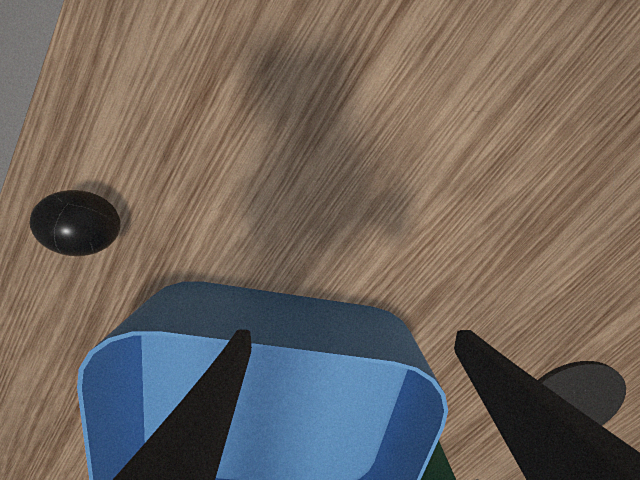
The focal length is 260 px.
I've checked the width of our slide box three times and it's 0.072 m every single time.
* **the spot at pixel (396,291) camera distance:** 0.201 m
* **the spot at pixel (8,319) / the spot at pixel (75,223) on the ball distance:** 0.138 m
